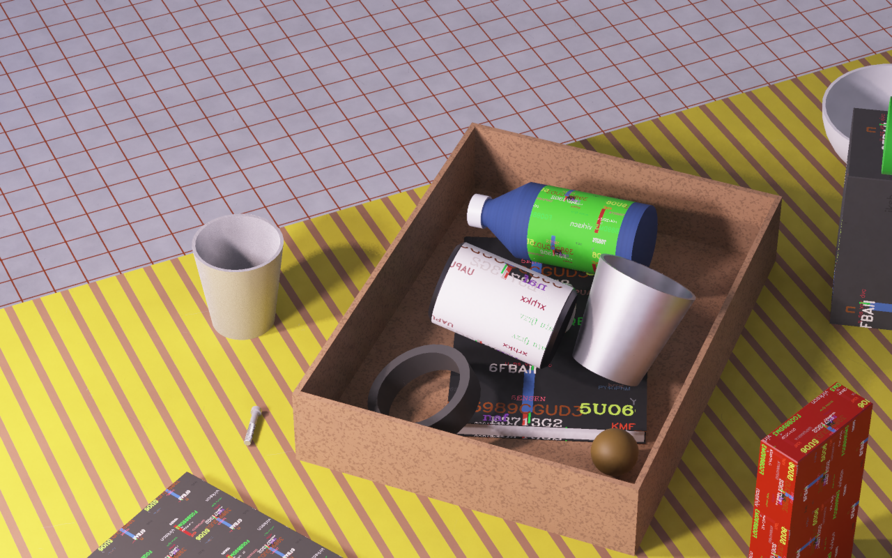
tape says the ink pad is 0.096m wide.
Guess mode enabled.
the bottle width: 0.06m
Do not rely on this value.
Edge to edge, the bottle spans 0.07m.
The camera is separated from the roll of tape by 2.16m.
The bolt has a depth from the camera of 2.15m.
